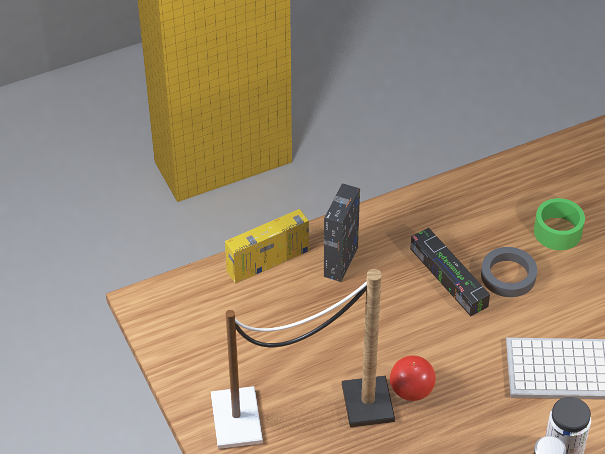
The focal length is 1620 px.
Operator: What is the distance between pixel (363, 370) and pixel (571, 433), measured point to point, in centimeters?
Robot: approx. 38 cm
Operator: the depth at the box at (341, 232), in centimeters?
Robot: approx. 303 cm
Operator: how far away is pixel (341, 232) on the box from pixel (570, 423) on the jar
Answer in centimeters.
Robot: approx. 57 cm
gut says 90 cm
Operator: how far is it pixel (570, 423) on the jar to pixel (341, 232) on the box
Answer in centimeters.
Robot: approx. 57 cm
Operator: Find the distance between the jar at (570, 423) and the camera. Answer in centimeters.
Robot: approx. 277 cm
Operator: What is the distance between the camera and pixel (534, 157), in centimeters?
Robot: approx. 336 cm
